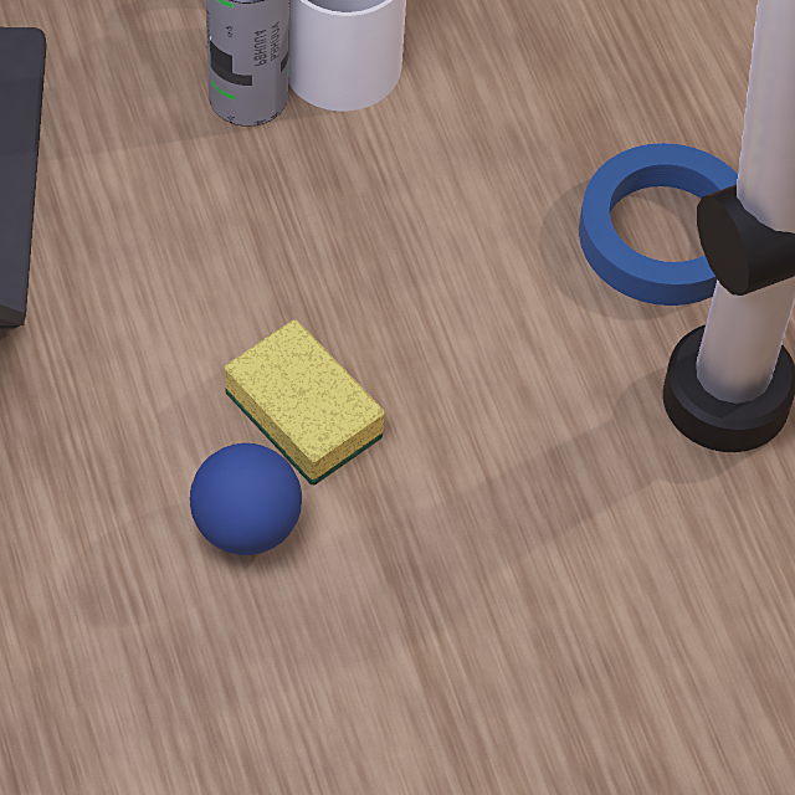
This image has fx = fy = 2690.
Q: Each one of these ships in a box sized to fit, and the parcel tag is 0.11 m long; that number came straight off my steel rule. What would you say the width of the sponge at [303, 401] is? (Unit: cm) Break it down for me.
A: Distance from the camera ≈ 164.5 cm
Edges: (266, 436), (341, 366)
Apparent size = √((341 − 266)² + (436 − 366)²) = 103 px
Real size = distance from the camera × apparent size ÷ focal length = 164.5 × 103 ÷ 2690 = 6.3 cm
